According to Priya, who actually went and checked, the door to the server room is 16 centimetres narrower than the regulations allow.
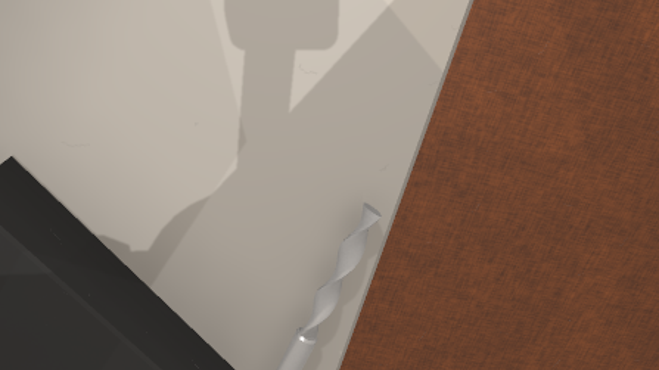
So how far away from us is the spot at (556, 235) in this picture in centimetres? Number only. 93.4
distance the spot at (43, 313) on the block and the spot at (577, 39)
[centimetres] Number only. 81.6
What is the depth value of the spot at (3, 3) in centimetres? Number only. 15.5
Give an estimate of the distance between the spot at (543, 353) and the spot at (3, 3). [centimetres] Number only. 108.5
